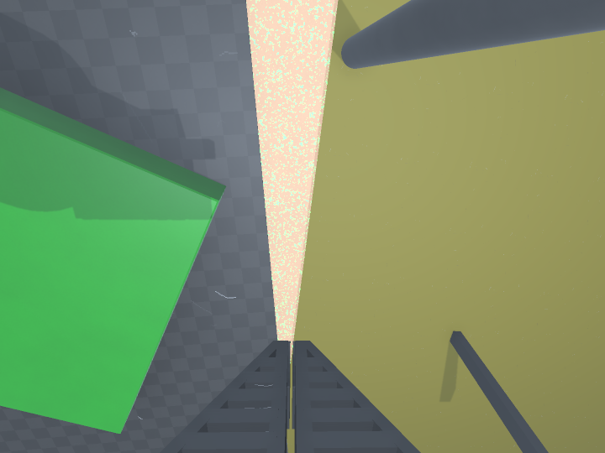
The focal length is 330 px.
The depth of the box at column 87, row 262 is 18.3 cm.
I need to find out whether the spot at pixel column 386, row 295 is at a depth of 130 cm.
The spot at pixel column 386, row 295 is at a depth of 138.7 cm.
